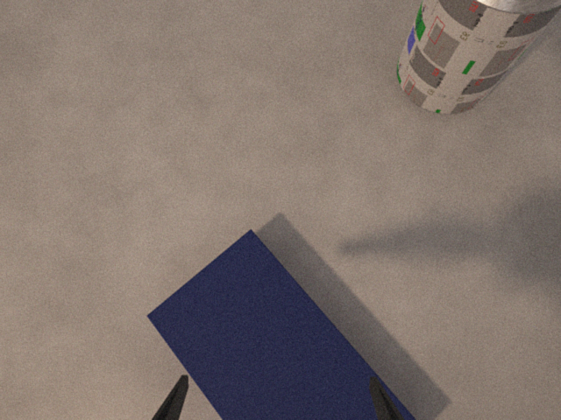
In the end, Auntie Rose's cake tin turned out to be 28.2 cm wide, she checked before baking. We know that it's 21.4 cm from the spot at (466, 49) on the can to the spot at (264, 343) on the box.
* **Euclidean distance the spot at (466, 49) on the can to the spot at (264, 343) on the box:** 21.4 cm
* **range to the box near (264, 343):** 22.8 cm
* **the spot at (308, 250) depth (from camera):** 27.3 cm
